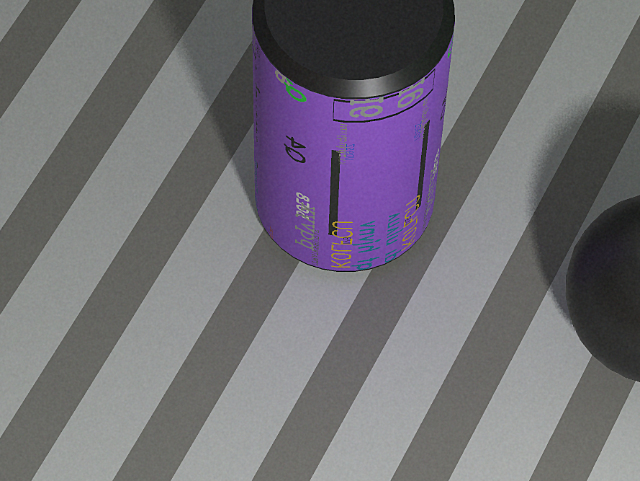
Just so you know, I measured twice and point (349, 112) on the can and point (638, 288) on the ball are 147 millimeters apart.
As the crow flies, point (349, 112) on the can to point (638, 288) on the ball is 147 millimeters.
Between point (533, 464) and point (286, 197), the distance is 161 millimeters.
